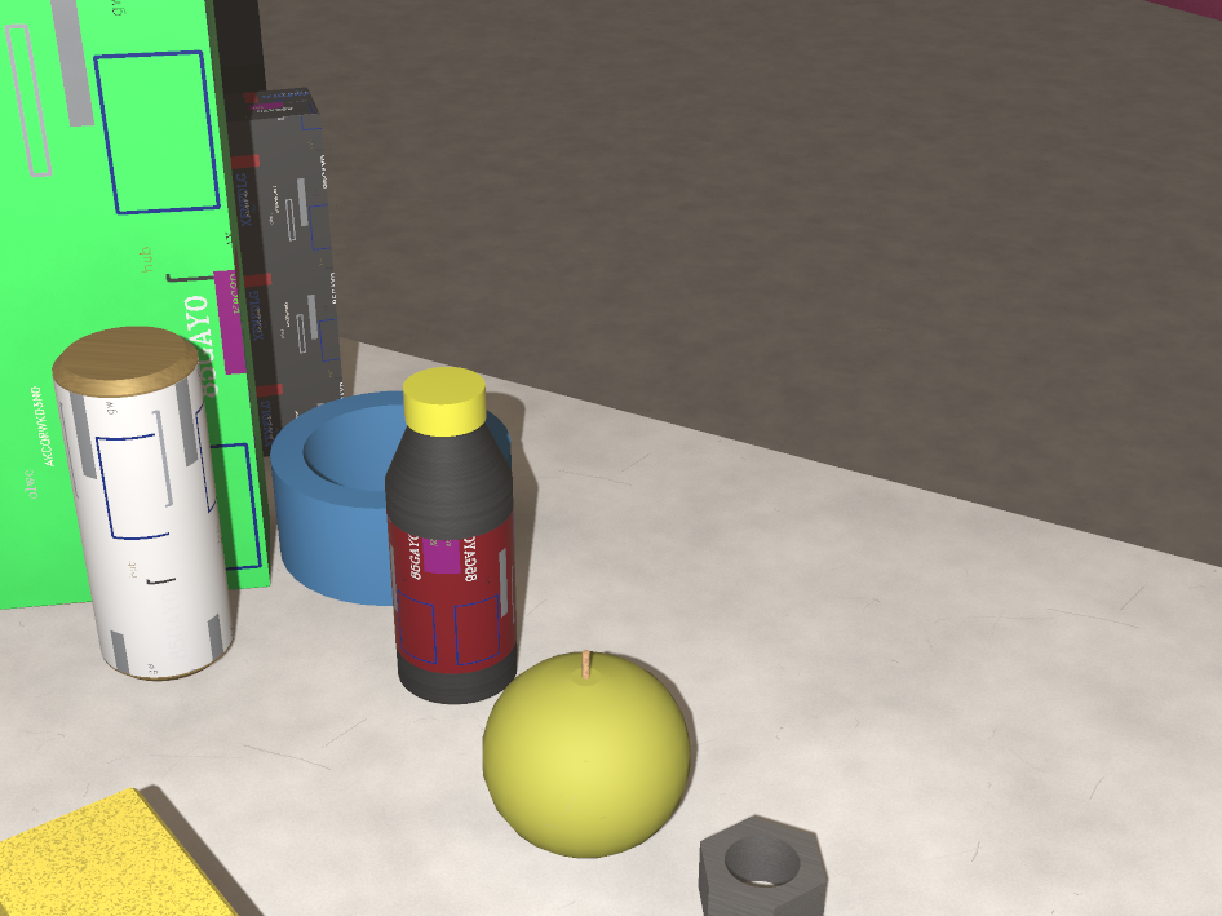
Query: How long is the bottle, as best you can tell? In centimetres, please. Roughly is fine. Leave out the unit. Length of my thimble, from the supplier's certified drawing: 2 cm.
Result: 13
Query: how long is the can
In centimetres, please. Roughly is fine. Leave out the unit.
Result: 14
